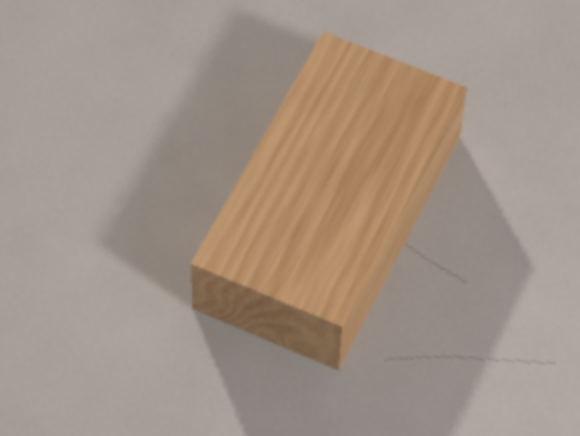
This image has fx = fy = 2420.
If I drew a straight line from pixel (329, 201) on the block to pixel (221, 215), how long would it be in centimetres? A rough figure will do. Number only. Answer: 2
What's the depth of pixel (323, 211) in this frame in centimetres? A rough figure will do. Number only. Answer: 51
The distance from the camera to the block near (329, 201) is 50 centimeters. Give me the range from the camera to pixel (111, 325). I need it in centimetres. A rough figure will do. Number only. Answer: 51
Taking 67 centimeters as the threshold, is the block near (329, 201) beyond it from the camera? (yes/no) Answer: no
